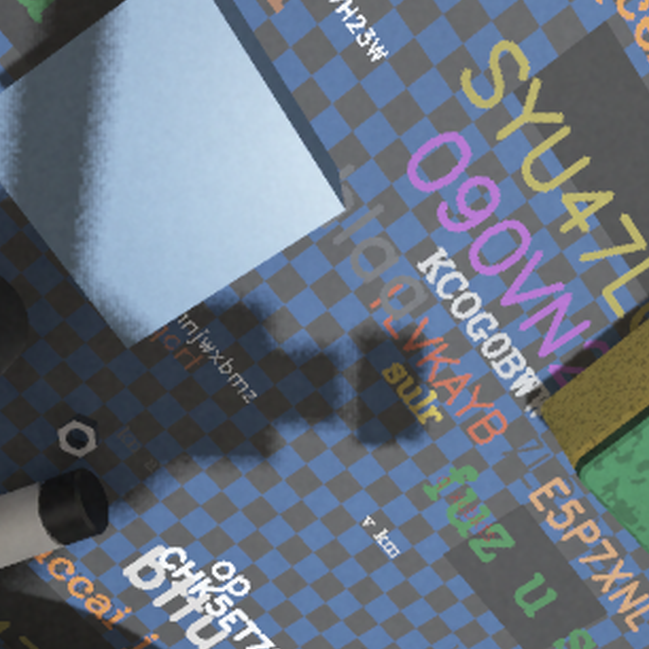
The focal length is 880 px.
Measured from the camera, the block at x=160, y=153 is 6 inches away.
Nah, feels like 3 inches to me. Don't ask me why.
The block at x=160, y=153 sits 6 inches from the camera.
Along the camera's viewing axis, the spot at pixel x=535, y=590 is 10 inches out.
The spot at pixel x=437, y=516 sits 10 inches from the camera.
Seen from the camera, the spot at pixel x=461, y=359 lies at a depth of 9 inches.
